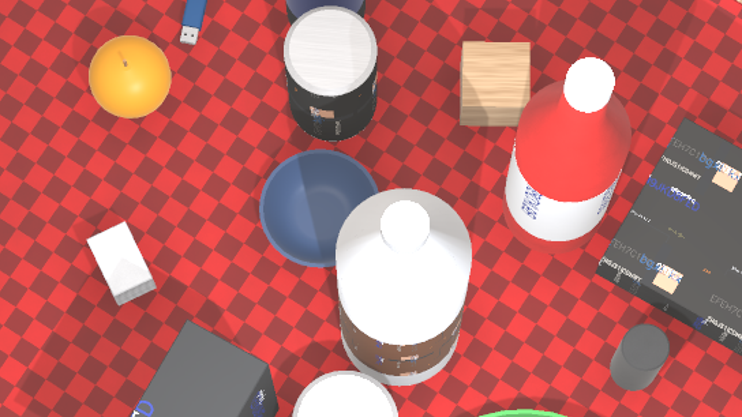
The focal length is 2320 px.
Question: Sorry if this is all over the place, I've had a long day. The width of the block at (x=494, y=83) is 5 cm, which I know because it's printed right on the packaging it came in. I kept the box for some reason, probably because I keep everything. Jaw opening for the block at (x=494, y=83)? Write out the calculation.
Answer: Actual size ≈ 5.0 cm (from the question)
Answer: 5.0 cm
